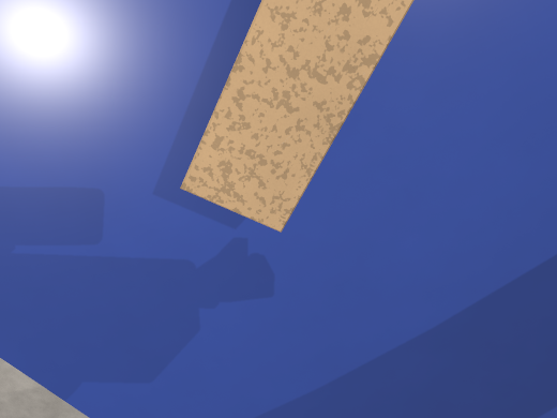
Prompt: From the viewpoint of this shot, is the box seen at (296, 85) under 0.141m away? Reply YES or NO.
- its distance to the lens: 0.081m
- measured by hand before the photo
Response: YES

